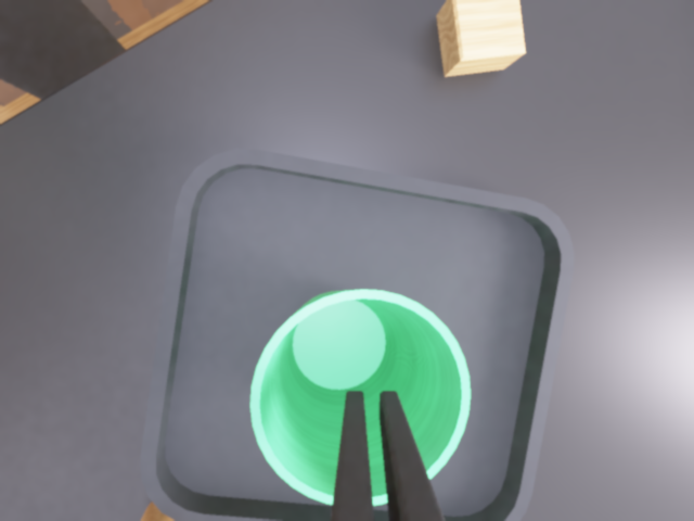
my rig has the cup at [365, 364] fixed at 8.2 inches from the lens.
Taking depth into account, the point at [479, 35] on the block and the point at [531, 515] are 8.7 inches apart.
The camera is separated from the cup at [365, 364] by 8.2 inches.
